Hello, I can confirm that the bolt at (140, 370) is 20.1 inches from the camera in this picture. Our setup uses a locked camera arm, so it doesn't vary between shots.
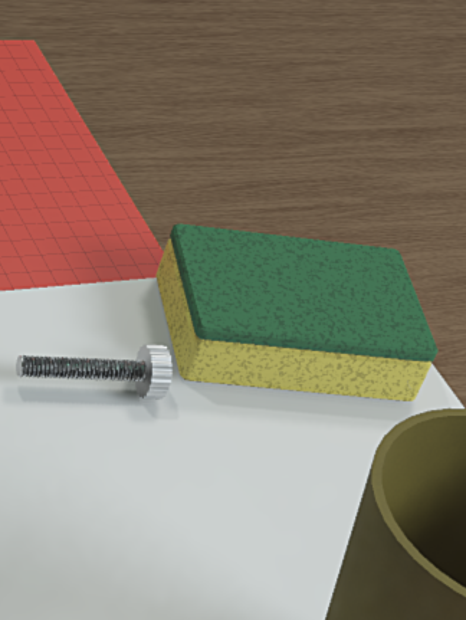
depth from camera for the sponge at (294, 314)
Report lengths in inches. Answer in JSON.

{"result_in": 20.8}

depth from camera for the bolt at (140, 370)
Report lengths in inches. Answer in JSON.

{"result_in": 20.1}

